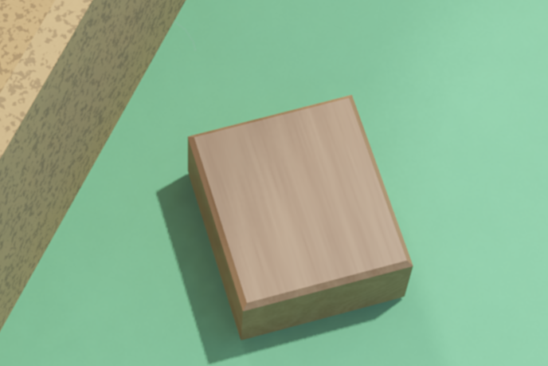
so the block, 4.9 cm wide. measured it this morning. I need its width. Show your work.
Physical size = 4.9 cm (your figure)
There's nothing to calculate: the width is 4.9 cm.
